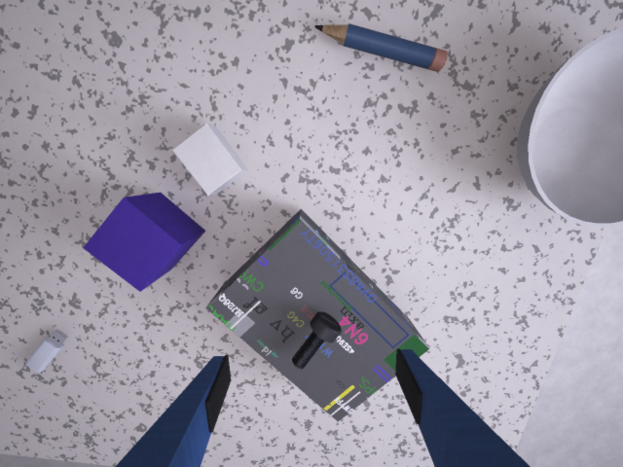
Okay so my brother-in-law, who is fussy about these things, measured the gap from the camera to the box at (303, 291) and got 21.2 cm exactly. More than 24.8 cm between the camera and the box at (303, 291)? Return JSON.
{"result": false}
